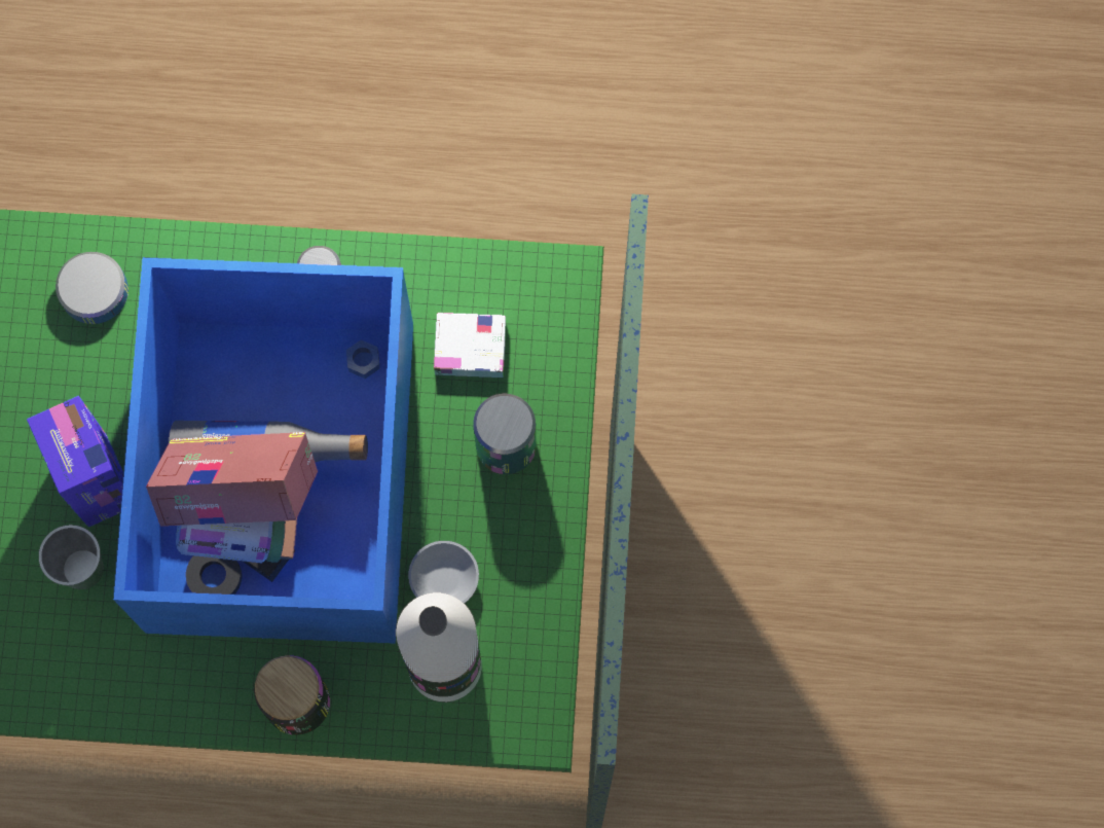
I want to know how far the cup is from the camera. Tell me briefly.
The camera is 2.93 metres from the cup.

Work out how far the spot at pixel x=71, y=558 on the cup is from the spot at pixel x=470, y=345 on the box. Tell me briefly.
~0.55 metres

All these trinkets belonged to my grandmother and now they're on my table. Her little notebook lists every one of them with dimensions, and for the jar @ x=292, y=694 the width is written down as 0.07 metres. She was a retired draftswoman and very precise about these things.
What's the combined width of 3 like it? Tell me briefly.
Going by the figure you gave, it's 0.21 metres.

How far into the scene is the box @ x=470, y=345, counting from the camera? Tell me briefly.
The depth is 2.75 metres.

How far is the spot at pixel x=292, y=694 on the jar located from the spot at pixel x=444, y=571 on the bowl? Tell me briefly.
I get 0.25 metres.

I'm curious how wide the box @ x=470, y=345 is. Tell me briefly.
0.08 metres

